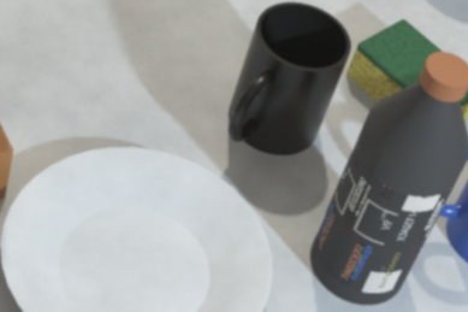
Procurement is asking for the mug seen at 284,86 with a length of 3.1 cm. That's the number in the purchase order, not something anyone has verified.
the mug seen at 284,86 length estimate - 11.4 cm
